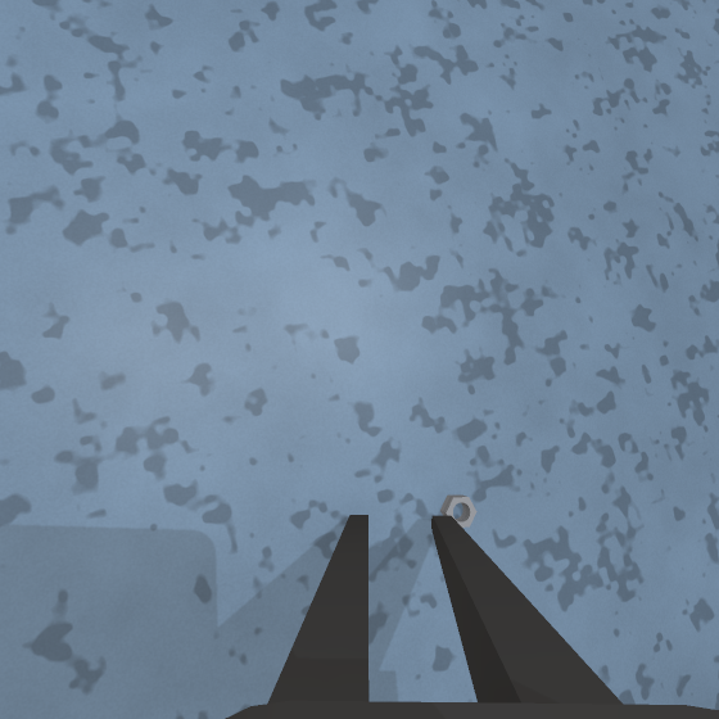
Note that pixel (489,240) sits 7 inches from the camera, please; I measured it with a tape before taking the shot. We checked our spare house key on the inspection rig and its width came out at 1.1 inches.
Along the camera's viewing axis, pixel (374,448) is 6 inches out.
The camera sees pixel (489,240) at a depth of 7 inches.
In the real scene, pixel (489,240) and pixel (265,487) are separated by 5 inches, point to point.
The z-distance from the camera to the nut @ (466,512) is 6 inches.
